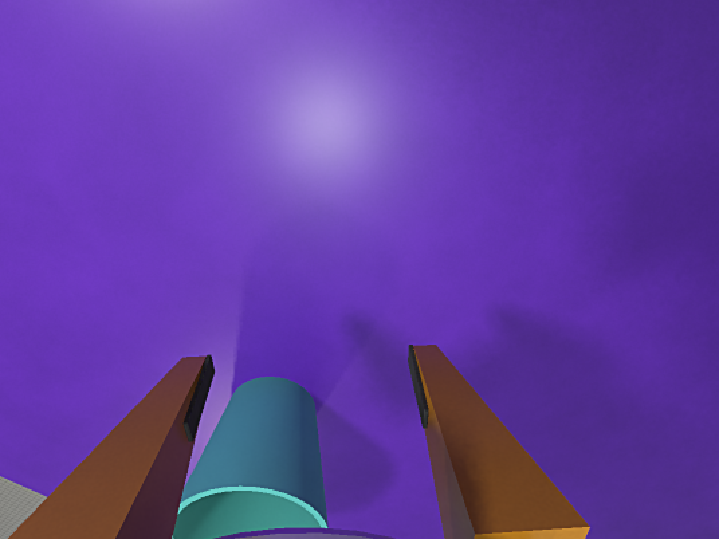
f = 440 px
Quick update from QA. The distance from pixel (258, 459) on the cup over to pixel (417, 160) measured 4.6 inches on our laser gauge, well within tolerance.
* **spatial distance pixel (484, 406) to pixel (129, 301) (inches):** 5.9
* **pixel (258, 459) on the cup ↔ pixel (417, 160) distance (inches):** 4.6
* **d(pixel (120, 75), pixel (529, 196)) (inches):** 5.6
